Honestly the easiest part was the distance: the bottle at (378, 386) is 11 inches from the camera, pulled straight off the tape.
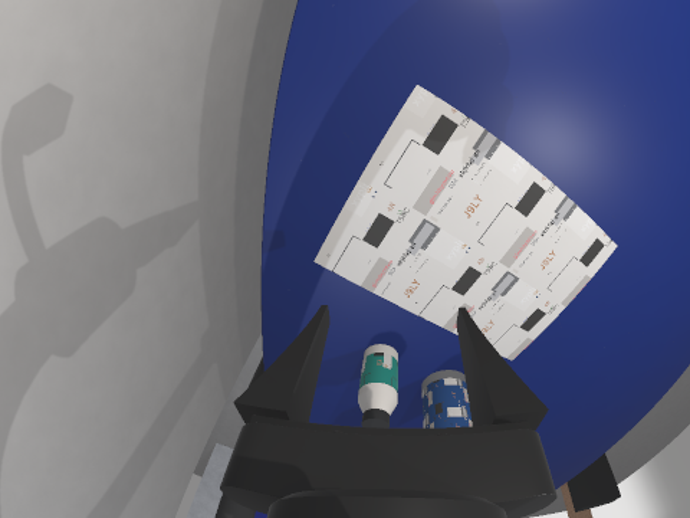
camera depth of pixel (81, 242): 11.2 inches
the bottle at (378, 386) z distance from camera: 11 inches
